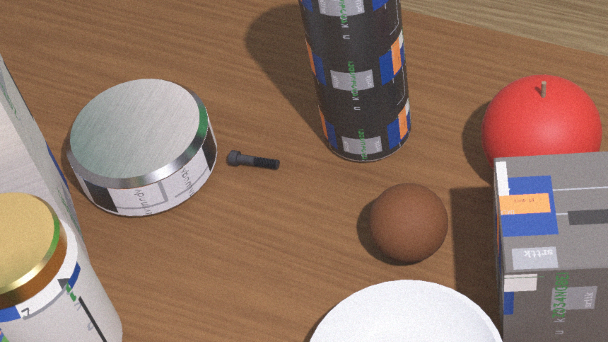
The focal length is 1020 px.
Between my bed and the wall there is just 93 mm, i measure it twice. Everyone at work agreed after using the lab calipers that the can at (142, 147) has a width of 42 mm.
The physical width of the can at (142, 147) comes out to 42 mm.
